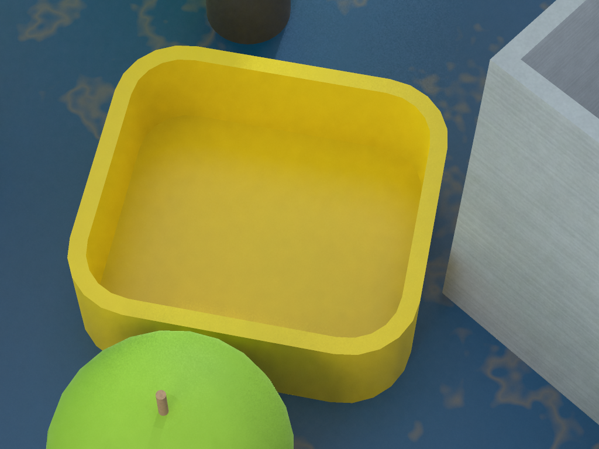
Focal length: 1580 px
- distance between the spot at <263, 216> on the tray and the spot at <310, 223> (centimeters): 1.4
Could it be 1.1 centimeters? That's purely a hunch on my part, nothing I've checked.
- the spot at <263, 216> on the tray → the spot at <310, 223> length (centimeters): 1.4
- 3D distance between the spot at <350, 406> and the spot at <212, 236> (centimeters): 6.7
